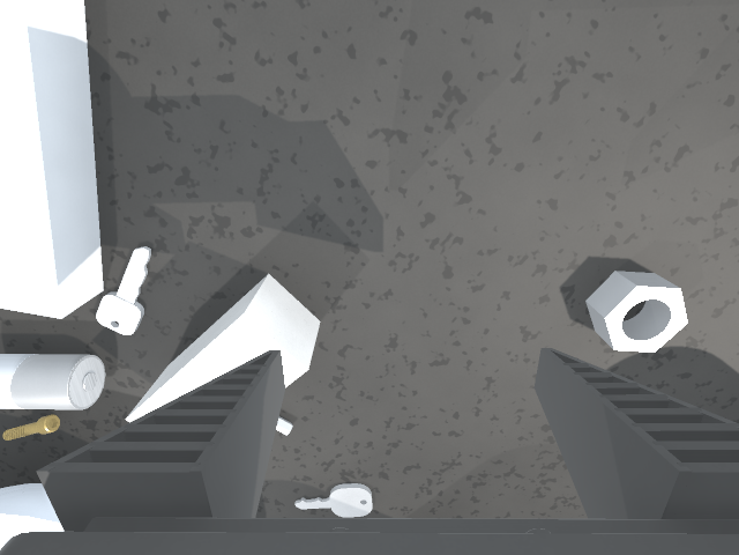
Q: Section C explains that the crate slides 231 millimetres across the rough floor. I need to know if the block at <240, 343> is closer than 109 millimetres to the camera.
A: No.
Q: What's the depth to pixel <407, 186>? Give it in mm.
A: 167 millimetres.
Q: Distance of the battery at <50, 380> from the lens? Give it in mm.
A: 180 millimetres.
